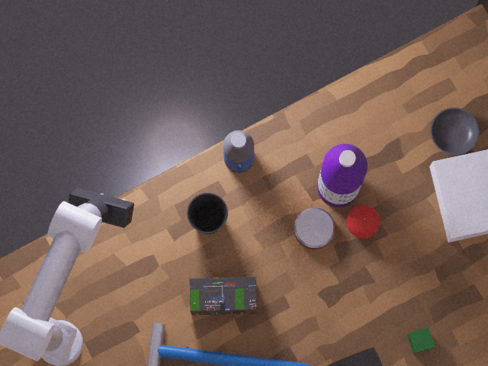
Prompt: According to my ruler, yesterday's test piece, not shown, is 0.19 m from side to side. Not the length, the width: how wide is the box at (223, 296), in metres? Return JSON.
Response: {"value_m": 0.07}

